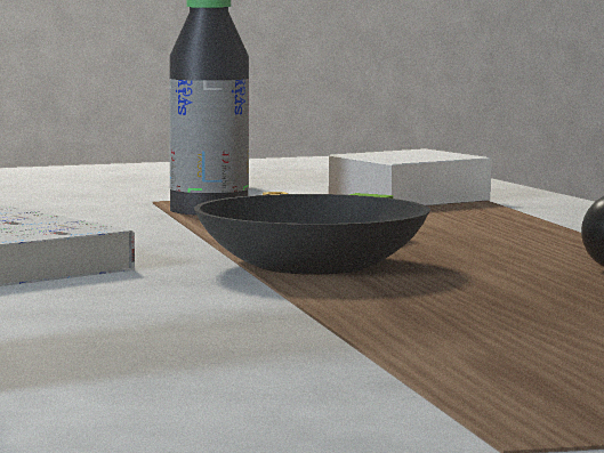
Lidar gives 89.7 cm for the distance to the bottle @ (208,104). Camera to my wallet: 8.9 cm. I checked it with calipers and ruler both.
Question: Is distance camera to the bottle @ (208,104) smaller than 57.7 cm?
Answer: No.

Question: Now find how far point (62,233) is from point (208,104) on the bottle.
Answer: Straight line: 18.7 cm.

